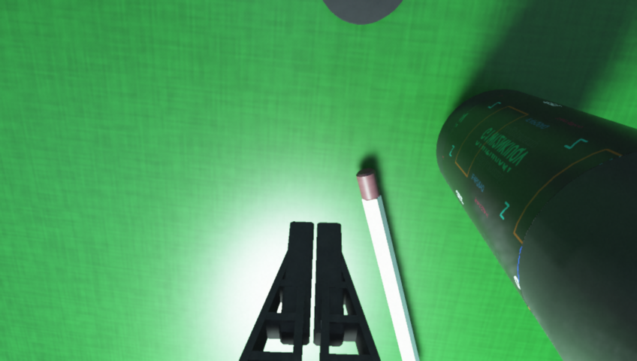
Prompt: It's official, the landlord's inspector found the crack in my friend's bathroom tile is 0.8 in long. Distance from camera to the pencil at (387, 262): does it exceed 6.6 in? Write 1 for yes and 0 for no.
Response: 1

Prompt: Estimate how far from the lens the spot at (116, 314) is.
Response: 9.6 in

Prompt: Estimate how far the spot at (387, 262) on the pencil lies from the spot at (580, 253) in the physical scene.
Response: 5.3 in

